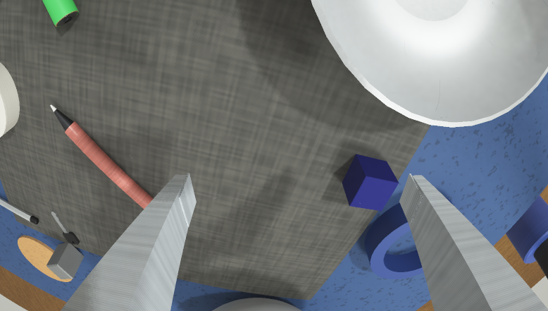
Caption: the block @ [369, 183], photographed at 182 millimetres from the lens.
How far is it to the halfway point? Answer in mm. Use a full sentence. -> Going by the figure you gave, it's 91 millimetres.
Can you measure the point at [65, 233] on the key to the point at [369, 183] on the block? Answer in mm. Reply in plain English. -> Straight-line distance, the point at [65, 233] on the key to the point at [369, 183] on the block: 319 millimetres.
